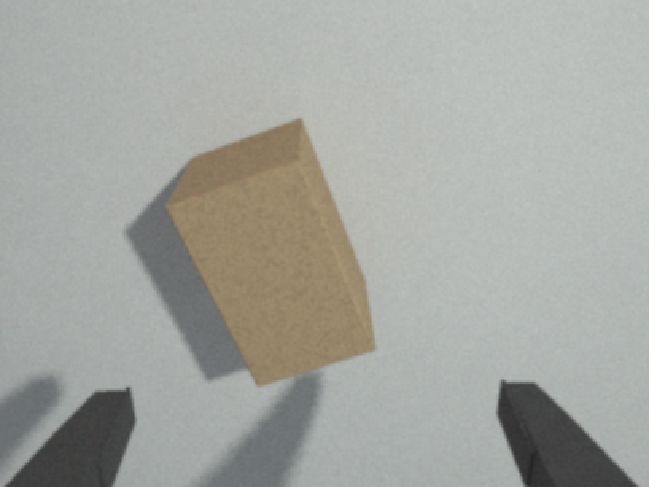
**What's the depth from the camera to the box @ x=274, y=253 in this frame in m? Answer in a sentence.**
The distance between the lens and the box @ x=274, y=253 is 0.226 m.

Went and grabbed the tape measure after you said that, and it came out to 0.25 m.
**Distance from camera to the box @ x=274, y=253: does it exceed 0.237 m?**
yes

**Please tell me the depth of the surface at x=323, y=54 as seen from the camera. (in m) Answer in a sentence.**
The surface at x=323, y=54 has a depth from the camera of 0.275 m.

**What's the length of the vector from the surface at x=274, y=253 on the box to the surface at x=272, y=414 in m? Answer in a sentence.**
Taking depth into account, the surface at x=274, y=253 on the box and the surface at x=272, y=414 are 0.148 m apart.

